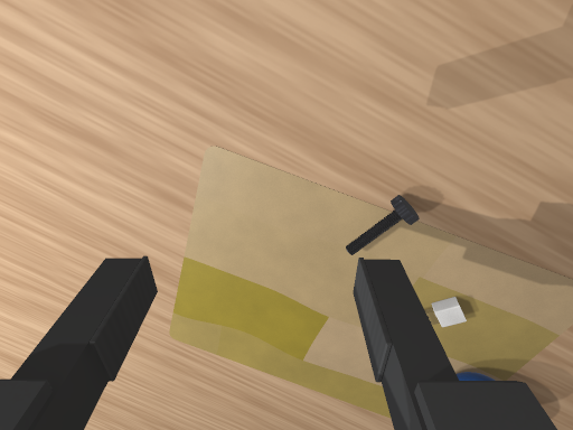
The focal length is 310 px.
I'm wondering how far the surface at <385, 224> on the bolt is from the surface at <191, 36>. About 15.7 cm.
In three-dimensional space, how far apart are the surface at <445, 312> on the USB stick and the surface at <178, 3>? About 25.7 cm.
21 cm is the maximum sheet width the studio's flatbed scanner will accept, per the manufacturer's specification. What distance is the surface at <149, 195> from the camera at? About 22.6 cm.
